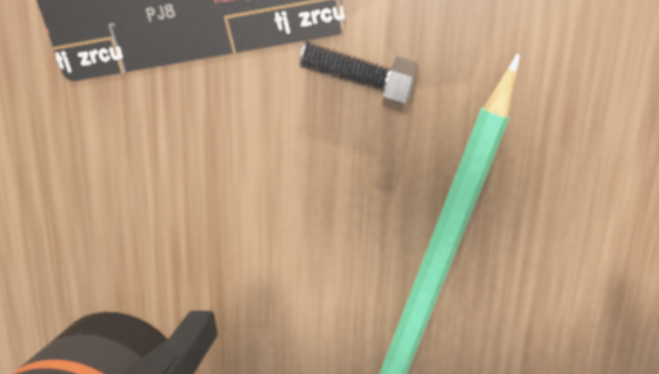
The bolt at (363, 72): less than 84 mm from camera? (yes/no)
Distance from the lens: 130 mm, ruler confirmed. No
